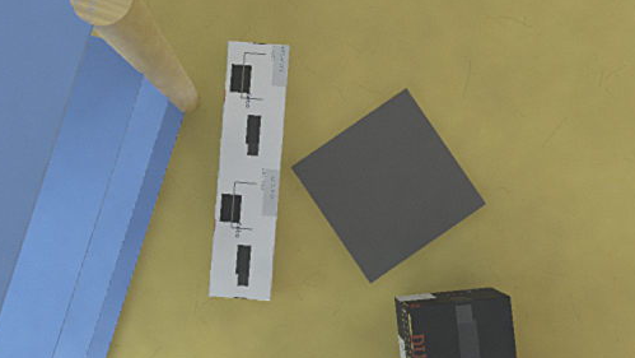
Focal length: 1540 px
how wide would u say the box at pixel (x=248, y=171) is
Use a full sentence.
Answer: Edge to edge, the box at pixel (x=248, y=171) spans 43 mm.
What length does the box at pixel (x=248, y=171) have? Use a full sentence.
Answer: The longest visible dimension of the box at pixel (x=248, y=171) is 181 mm.
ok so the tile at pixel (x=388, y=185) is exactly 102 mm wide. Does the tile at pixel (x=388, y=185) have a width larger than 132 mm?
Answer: no
